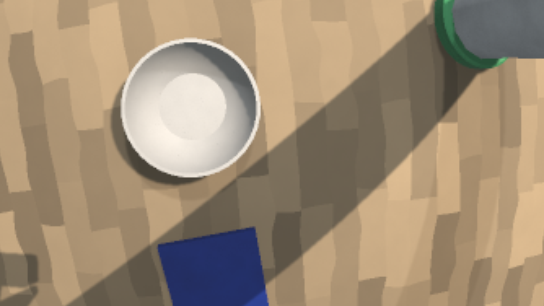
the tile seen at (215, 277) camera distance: 34.8 cm
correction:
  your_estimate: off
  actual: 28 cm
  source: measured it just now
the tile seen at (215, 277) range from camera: 28 cm
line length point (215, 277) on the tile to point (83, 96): 15.9 cm
